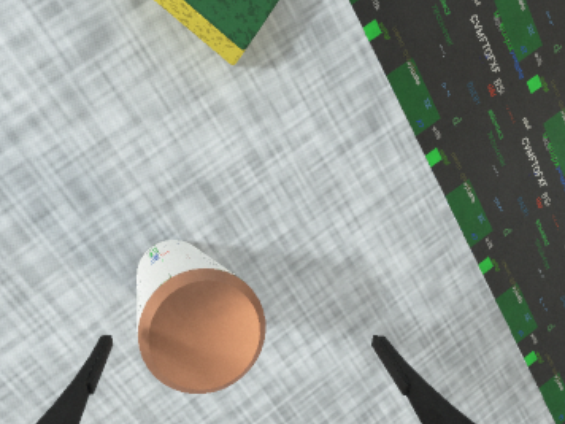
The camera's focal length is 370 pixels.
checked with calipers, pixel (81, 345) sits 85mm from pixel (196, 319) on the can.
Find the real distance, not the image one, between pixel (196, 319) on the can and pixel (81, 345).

85mm

